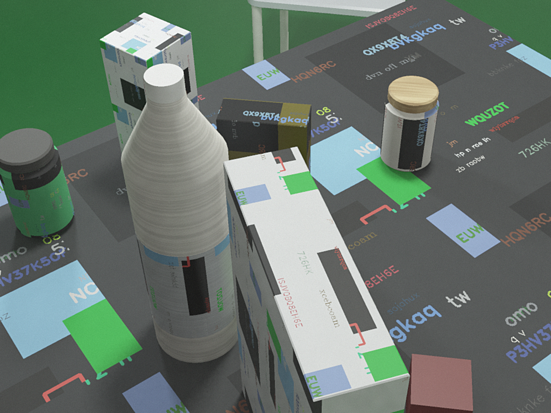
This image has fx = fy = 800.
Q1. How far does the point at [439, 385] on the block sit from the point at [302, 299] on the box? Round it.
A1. 0.28 meters

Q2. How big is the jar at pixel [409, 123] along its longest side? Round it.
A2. 0.12 meters

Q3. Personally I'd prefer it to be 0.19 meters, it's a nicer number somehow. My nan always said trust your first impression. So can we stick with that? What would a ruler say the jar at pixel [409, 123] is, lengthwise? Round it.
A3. 0.12 meters

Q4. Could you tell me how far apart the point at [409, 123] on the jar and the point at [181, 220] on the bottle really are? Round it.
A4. 0.38 meters

